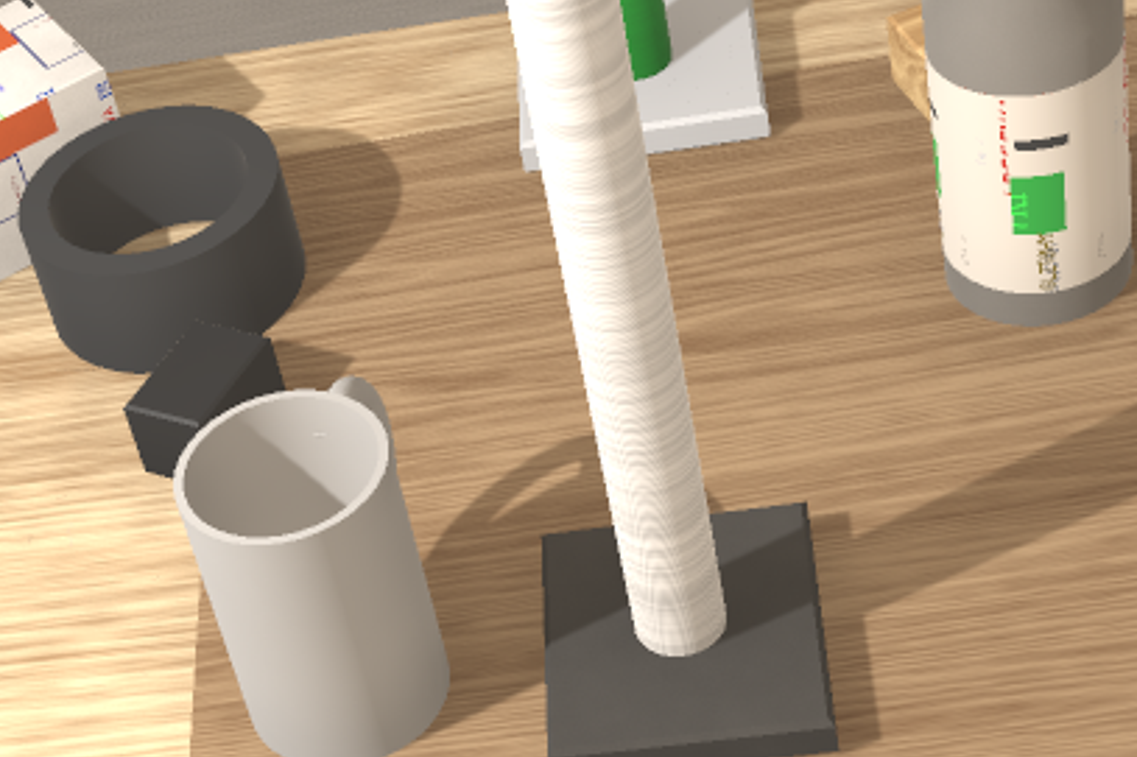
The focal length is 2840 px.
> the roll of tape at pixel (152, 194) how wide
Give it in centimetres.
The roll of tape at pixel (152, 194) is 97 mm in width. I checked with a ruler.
9.7 centimetres
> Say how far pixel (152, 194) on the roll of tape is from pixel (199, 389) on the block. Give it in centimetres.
14.2 centimetres
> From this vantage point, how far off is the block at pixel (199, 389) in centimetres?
98.2 centimetres
